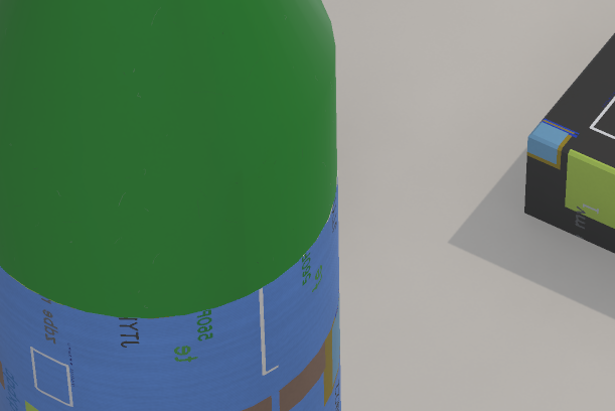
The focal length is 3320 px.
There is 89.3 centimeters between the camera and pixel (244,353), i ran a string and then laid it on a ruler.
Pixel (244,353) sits 89.3 centimeters from the camera.
